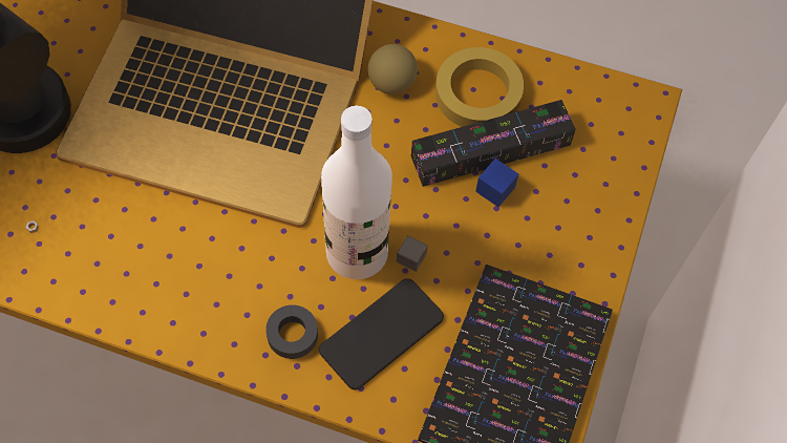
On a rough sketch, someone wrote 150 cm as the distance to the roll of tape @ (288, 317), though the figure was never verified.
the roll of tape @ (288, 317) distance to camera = 129.2 cm
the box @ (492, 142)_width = 5.3 cm
